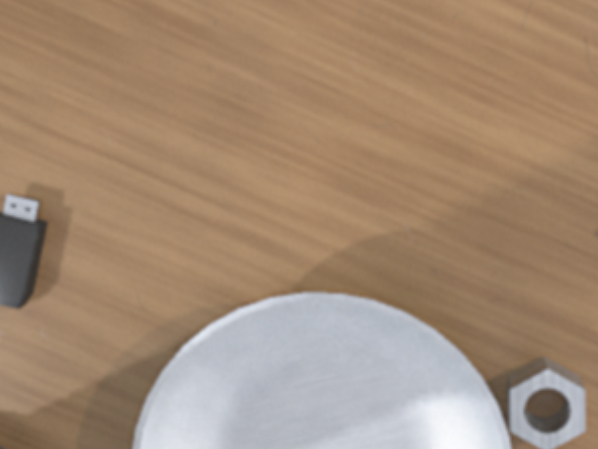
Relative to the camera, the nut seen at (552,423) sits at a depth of 339mm.
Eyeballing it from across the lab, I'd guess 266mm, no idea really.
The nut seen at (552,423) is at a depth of 339mm.
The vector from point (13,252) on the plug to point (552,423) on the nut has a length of 248mm.
